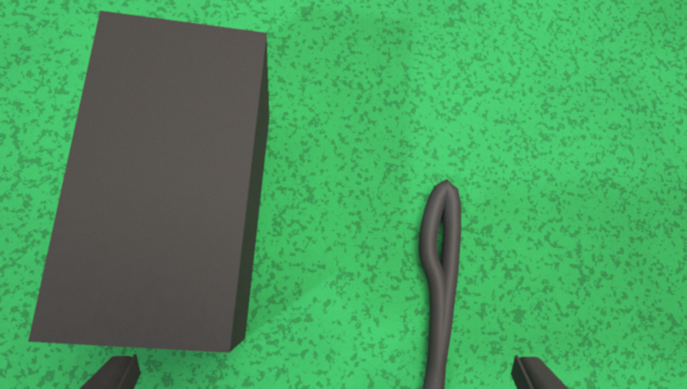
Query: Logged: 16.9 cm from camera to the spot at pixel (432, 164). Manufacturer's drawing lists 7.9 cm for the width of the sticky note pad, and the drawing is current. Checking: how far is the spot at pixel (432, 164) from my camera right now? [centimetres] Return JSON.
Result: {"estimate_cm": 16.9}
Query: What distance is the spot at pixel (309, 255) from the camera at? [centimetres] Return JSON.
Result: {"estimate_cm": 15.5}
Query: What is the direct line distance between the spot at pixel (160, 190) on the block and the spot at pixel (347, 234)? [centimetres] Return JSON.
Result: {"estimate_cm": 7.1}
